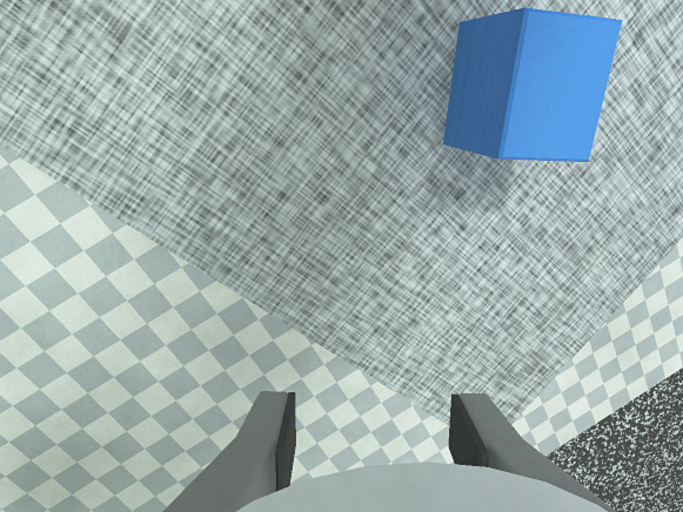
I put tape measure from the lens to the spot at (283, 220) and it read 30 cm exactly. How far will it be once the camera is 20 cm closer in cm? 10 cm.
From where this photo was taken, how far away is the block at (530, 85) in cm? 24.2 cm.
